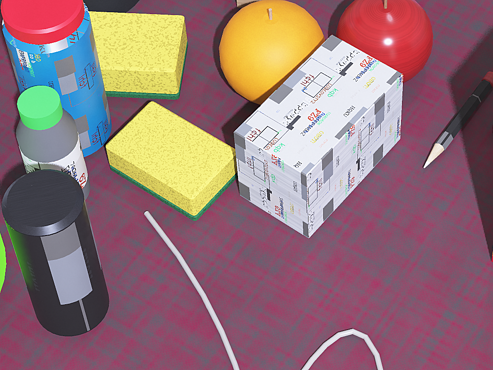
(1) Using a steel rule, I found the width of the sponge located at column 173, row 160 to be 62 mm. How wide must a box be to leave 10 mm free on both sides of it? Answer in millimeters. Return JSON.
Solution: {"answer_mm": 82}
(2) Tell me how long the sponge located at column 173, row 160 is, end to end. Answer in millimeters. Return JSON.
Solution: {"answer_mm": 91}
